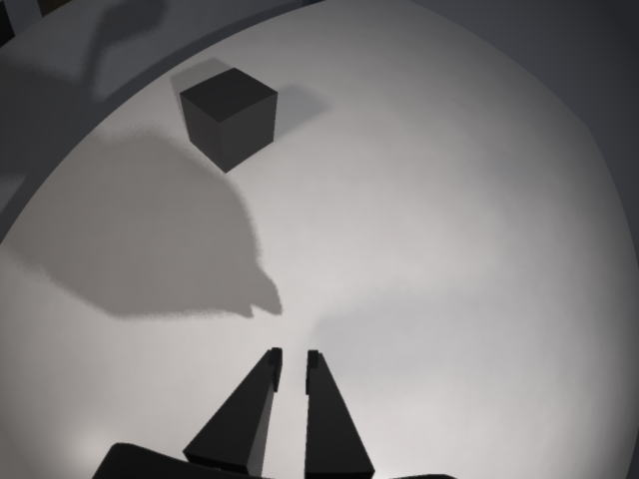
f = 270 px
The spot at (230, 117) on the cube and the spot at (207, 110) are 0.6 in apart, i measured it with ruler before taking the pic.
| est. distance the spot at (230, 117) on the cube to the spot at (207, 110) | 0.6 in |
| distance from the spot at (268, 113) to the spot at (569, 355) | 12.5 in |
